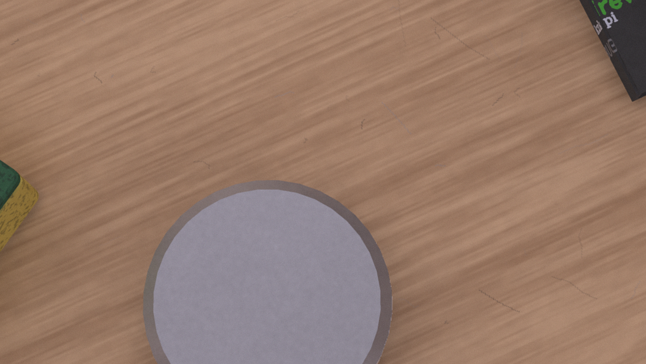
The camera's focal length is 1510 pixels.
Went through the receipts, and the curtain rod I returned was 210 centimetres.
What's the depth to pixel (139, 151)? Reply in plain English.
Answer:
The camera is 55.5 centimetres from pixel (139, 151).
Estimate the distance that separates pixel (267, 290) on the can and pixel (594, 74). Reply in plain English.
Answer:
Just about 15 centimetres.
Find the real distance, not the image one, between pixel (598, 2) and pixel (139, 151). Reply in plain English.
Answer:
approx 17.8 centimetres
